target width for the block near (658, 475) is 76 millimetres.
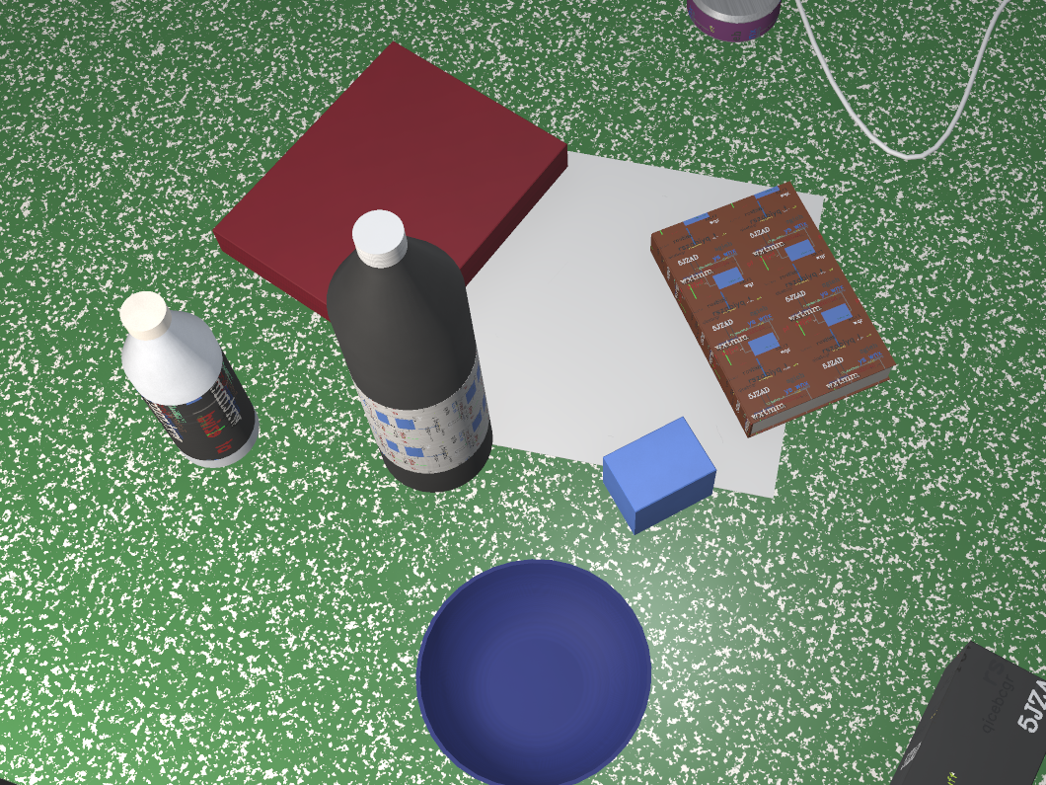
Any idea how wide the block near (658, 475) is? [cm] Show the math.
Distance ~ 105.0 cm
Endpoints: (613, 499), (704, 451)
Span in the image = sqrt((704 - 613)**2 + (499 - 451)**2) = 103 px
Focal length ~ 1420 px
Physical span = distance * span in the image / focal length = 105.0 * 103 / 1420 = 7.6 cm
